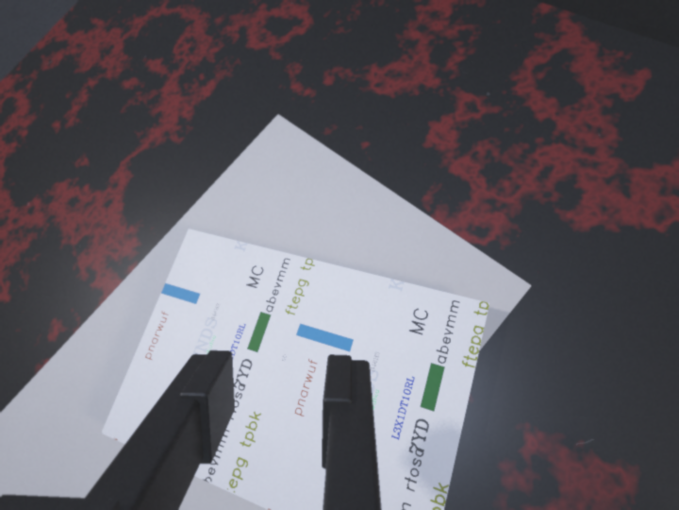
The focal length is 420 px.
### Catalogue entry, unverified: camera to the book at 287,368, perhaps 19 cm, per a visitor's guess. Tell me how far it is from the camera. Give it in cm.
approx. 22.9 cm

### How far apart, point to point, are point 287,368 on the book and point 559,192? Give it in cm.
approx. 18.3 cm

